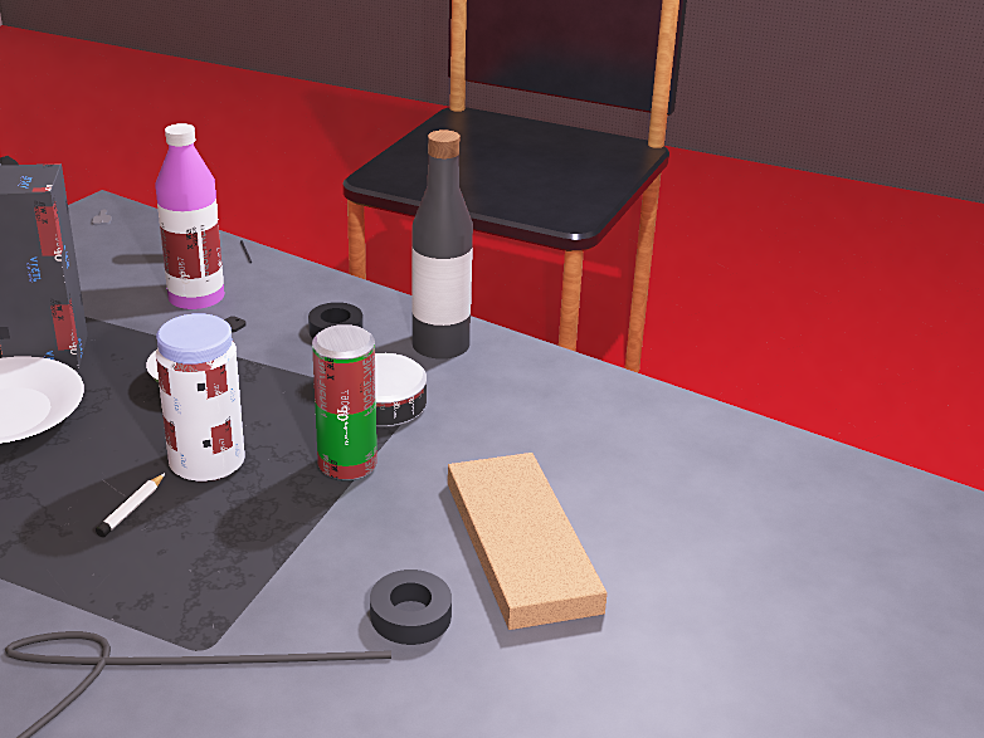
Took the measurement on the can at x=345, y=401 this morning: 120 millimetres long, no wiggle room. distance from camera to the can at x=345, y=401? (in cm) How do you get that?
True size = 12.0 cm (from the question)
Edge pixels: (342, 324), (347, 480)
Size in pixels = √((347 - 342)² + (480 - 324)²) = 156 px
Focal length ≈ 1260 px
Distance = focal length × true size / size in pixels = 1260 × 12.0 / 156 = 96.9 cm
